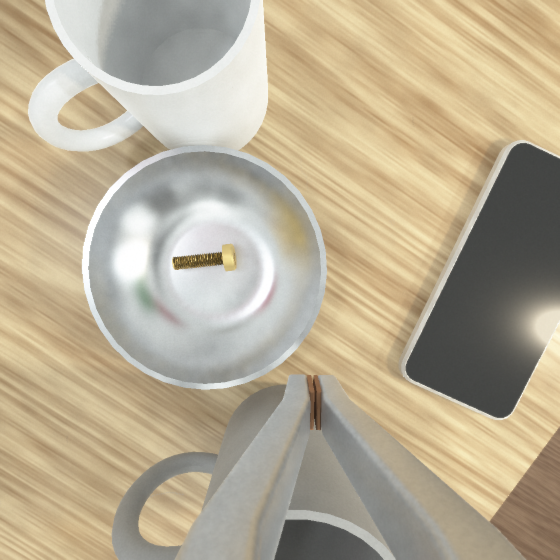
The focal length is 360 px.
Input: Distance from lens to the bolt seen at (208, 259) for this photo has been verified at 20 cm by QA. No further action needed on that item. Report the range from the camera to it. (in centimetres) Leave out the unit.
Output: 20
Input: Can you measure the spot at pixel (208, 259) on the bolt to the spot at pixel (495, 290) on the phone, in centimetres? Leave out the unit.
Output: 16.7
